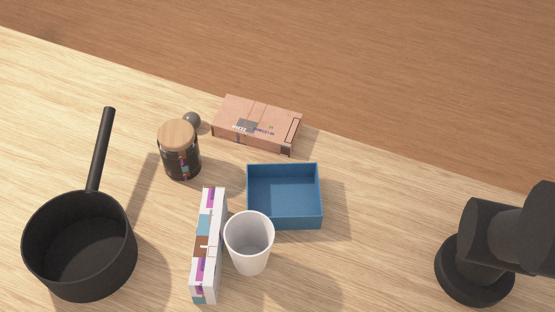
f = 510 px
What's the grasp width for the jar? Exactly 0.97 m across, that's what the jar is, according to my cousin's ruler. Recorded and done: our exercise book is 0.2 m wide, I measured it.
About 0.071 m, going by the photo. Is 0.97 m a typo?
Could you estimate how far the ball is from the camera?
1.048 m
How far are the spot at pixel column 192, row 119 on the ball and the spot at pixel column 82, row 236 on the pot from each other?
0.311 m
